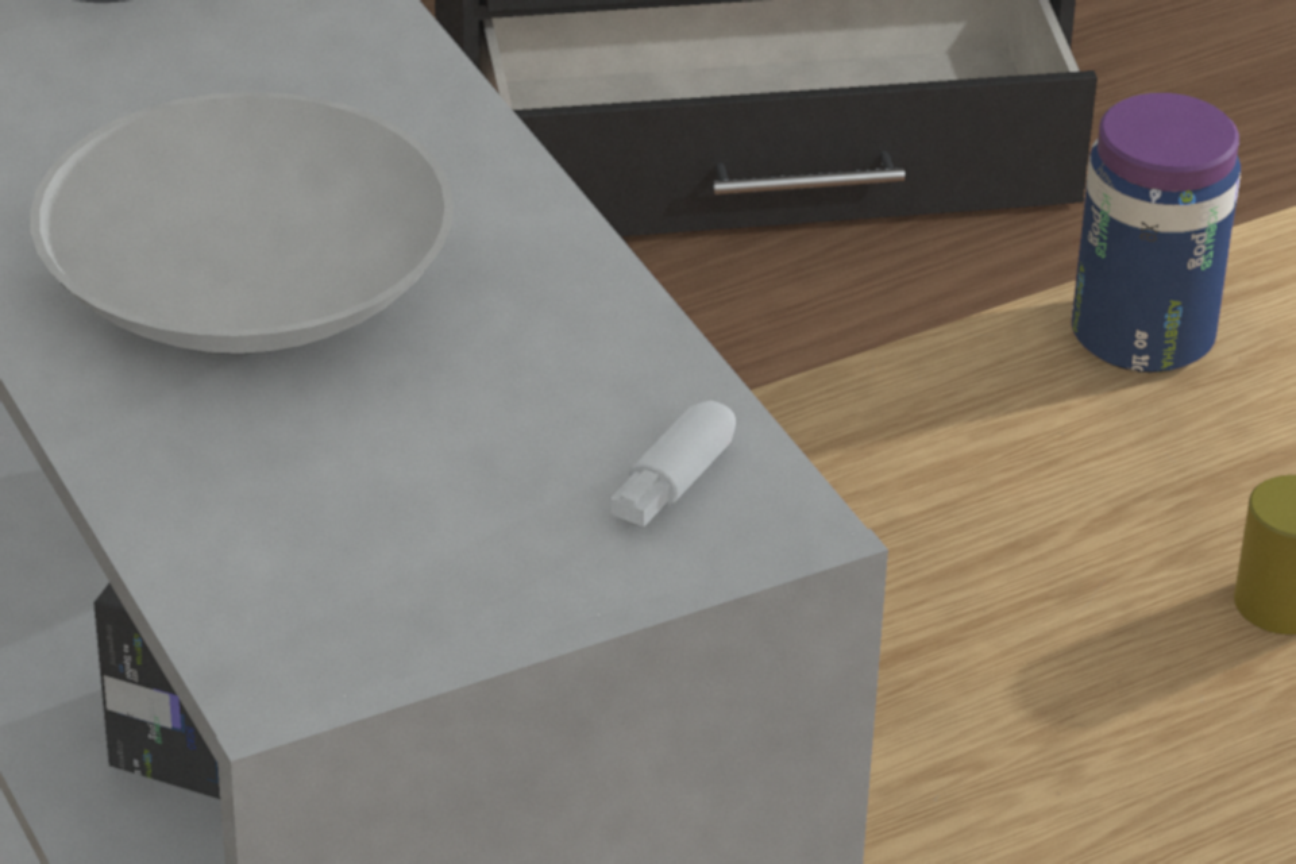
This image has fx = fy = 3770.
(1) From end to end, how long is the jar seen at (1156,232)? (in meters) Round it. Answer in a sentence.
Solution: I'd say 0.14m.
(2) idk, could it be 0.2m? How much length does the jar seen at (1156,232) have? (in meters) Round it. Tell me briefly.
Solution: Looks like 0.14m.
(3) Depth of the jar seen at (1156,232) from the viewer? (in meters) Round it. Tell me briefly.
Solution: Roughly 1.89m from the viewpoint.
